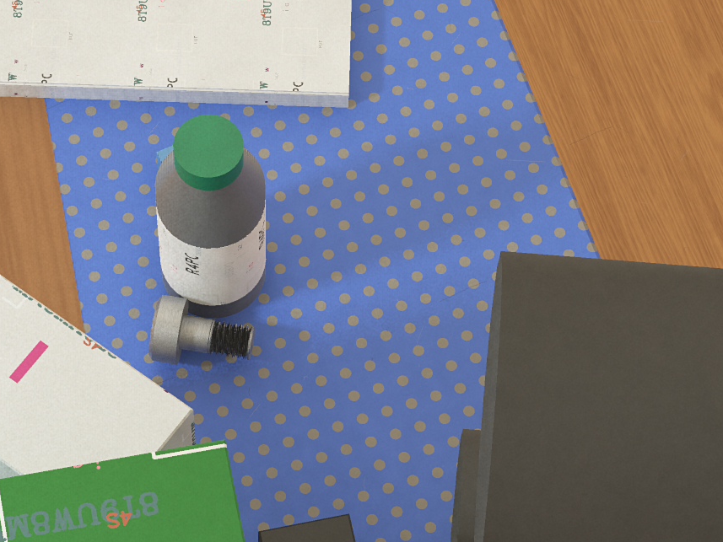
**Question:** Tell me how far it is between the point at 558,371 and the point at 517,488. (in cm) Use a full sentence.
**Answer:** A string stretched from the point at 558,371 to the point at 517,488 would measure 3.7 centimeters.

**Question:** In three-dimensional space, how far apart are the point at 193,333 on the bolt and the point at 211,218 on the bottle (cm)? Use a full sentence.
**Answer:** Measured point to point, the point at 193,333 on the bolt and the point at 211,218 on the bottle are 8 centimeters apart.

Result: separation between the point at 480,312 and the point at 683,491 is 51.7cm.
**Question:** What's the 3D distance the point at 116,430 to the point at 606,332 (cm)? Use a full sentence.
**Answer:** In the real scene, the point at 116,430 and the point at 606,332 are separated by 35 centimeters, point to point.

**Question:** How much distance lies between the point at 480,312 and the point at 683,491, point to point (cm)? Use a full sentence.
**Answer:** Between the point at 480,312 and the point at 683,491, the distance is 51.7 centimeters.

